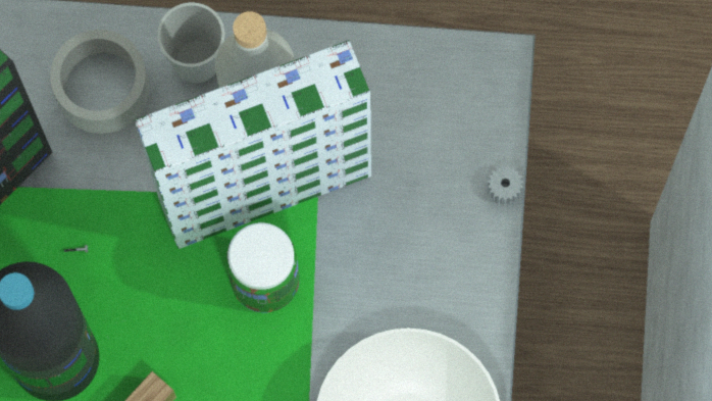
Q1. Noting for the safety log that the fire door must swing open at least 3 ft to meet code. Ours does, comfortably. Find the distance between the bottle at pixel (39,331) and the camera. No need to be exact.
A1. approx. 8 ft

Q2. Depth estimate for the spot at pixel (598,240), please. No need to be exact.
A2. approx. 12 ft

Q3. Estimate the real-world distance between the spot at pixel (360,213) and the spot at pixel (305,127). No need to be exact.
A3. approx. 1 ft

